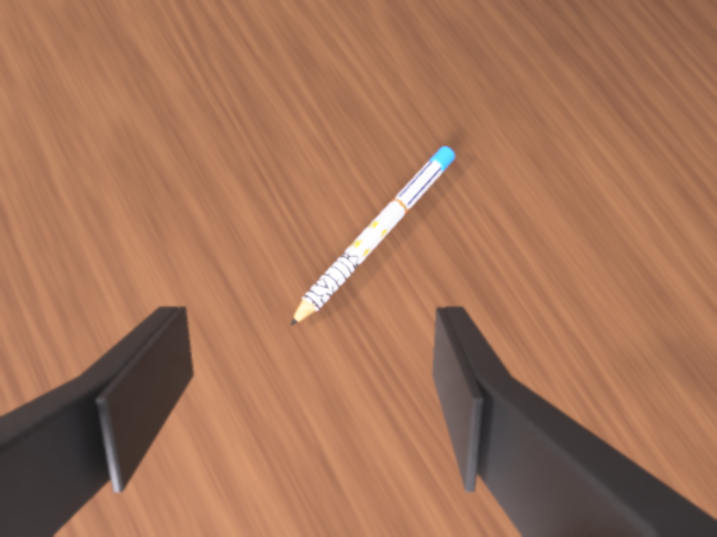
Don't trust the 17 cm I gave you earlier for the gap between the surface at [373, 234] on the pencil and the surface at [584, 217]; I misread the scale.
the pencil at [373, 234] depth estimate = 22.6 cm
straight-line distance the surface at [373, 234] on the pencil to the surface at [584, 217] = 11.4 cm
